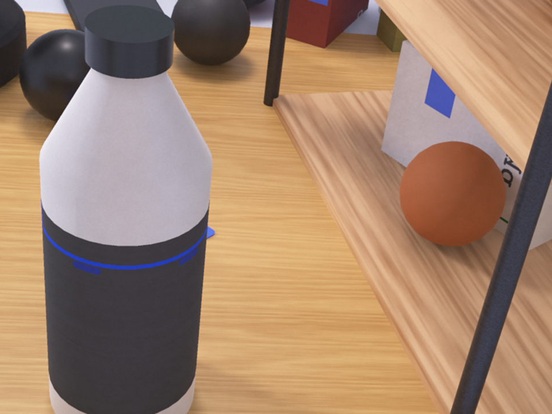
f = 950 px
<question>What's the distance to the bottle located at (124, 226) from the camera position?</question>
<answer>328 millimetres</answer>
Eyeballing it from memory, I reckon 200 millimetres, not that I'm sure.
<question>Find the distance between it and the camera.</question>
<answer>328 millimetres</answer>
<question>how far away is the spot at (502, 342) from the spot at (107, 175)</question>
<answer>231 millimetres</answer>
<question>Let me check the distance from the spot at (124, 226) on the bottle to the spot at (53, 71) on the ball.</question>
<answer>256 millimetres</answer>
